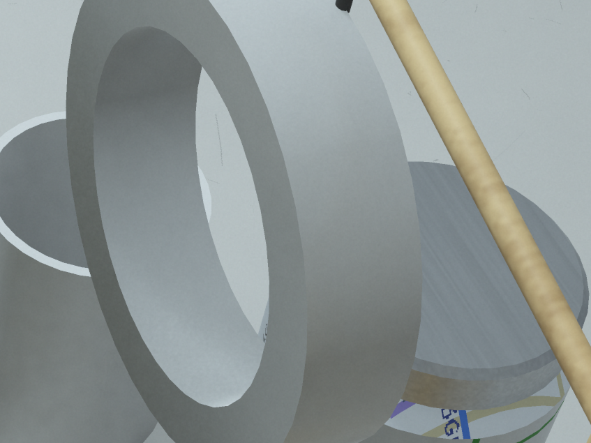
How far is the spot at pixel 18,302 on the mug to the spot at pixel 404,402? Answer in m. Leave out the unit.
0.132
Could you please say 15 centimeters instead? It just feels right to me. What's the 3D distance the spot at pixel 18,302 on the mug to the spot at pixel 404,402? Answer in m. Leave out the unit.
0.132
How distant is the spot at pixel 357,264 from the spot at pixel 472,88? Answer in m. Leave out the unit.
0.424
